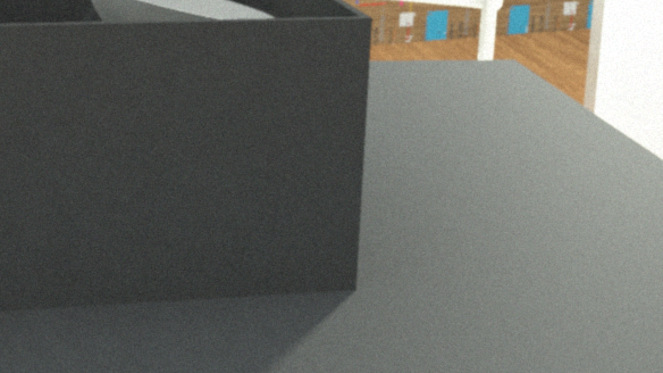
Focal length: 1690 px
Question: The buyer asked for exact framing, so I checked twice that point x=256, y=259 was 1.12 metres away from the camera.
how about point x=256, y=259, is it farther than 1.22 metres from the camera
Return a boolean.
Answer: false

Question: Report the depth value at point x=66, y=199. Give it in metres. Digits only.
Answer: 1.07

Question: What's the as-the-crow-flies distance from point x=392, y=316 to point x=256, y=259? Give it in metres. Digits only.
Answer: 0.1

